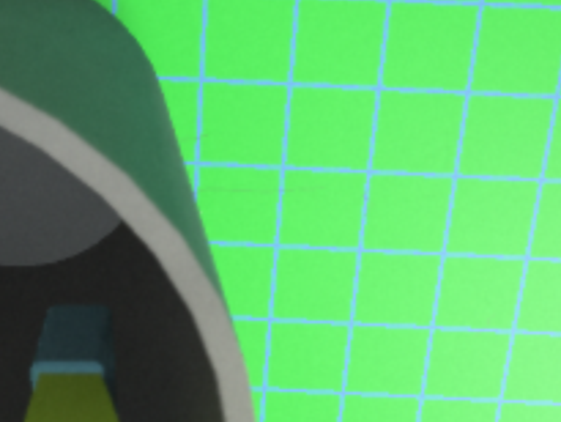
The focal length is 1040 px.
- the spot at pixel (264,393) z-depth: 23 centimeters
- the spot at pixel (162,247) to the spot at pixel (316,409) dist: 14 centimeters
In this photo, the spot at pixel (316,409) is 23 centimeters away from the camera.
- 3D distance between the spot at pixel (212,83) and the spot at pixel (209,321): 11 centimeters
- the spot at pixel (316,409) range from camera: 23 centimeters
